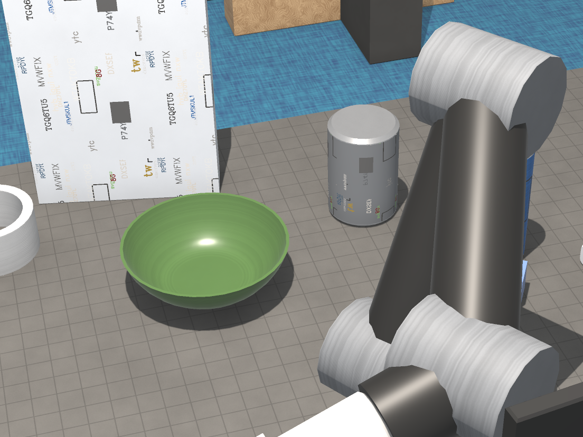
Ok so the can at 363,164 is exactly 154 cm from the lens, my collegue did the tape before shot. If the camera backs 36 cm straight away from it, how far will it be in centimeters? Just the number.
190
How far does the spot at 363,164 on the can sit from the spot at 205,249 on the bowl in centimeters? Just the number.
22.2
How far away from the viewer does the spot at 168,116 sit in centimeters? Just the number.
158.8
